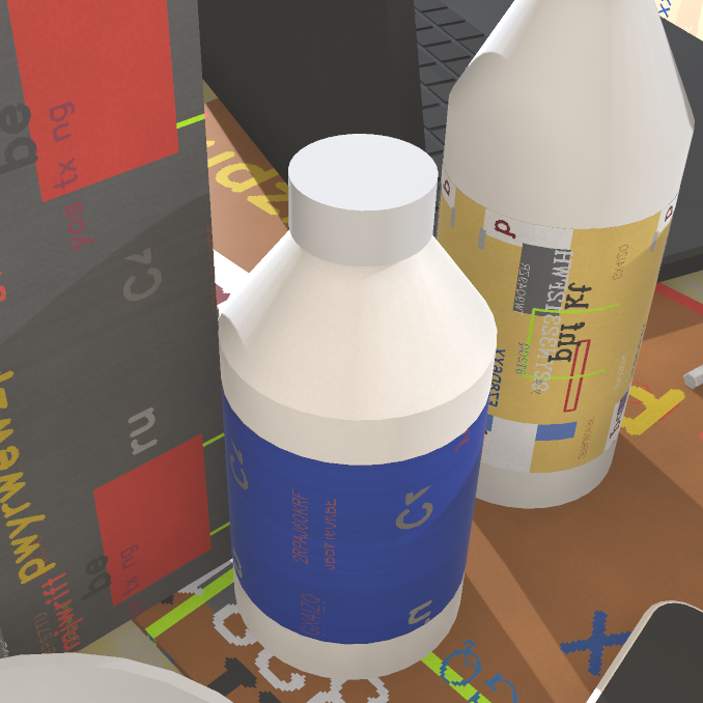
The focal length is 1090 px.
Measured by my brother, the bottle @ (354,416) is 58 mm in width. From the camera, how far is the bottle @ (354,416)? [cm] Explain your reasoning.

Actual size = 5.8 cm (given)
Opposite edges: (223, 406), (487, 406)
Size in pixels = 487 - 223 = 264 px
Distance from the camera = focal length * actual size / size in pixels = 1090 * 5.8 / 264 = 23.9 cm
